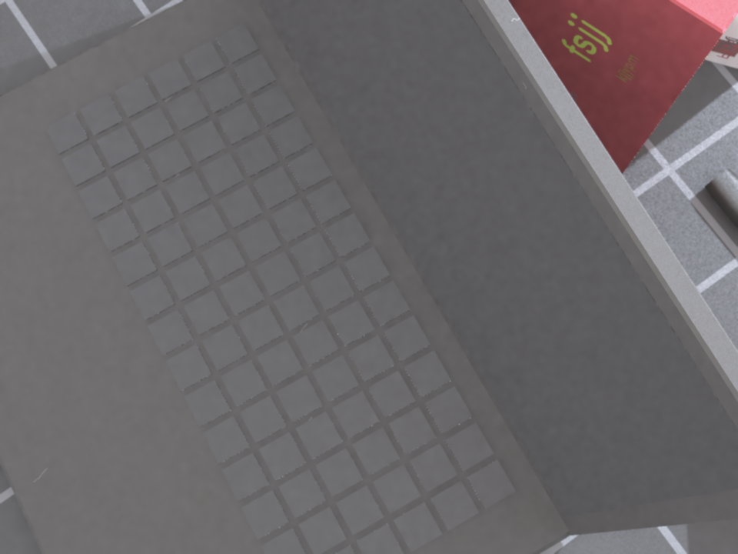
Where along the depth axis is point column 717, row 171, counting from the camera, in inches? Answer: 18.6 inches
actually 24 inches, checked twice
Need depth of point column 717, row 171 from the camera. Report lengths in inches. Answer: 24 inches
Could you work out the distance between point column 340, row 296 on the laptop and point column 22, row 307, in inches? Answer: 7.7 inches
